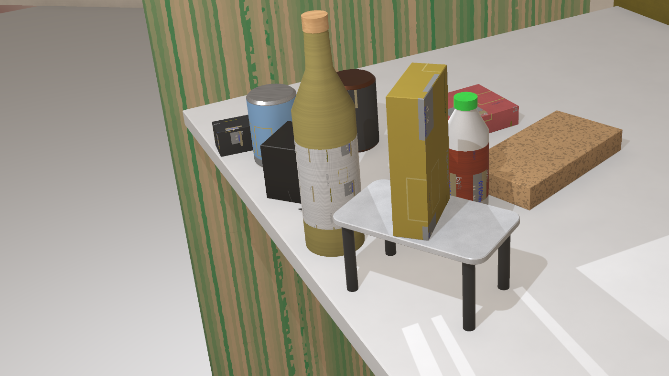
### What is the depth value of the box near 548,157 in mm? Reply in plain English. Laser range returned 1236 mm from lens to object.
The depth of the box near 548,157 is 1236 mm.

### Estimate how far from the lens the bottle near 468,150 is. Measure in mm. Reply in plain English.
The bottle near 468,150 has a depth from the camera of 1143 mm.

